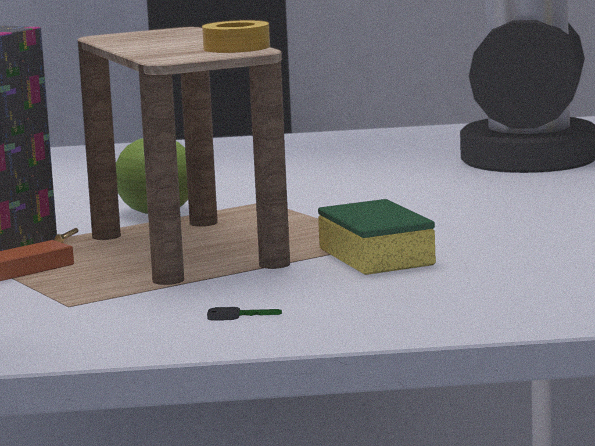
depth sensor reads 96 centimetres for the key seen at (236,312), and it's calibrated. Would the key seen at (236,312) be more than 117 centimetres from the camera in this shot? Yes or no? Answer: No
